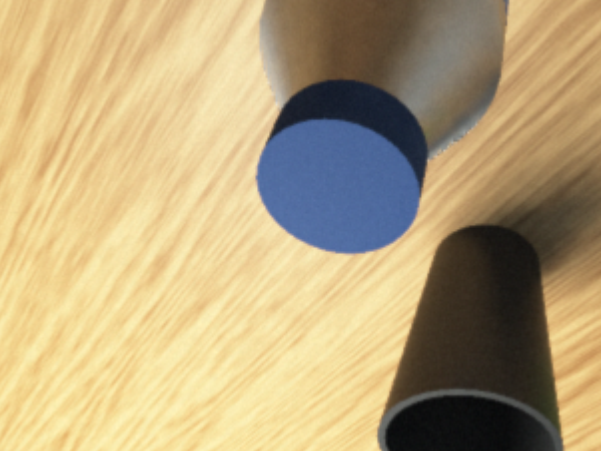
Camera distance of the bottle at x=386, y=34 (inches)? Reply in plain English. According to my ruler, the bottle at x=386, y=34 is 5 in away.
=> The bottle at x=386, y=34 has a depth from the camera of 5 in.
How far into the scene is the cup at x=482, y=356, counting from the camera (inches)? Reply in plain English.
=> The depth of the cup at x=482, y=356 is 9 in.
